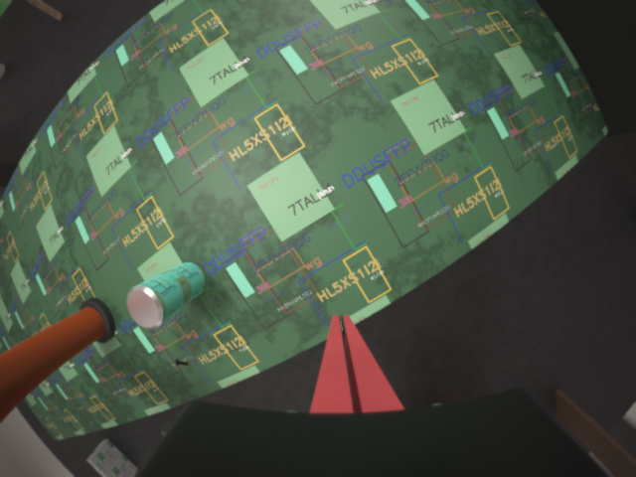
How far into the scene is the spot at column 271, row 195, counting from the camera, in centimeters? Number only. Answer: 37.2
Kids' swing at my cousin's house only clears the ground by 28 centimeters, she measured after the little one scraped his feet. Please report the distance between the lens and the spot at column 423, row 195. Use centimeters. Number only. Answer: 36.9
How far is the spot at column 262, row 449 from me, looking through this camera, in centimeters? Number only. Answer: 3.7
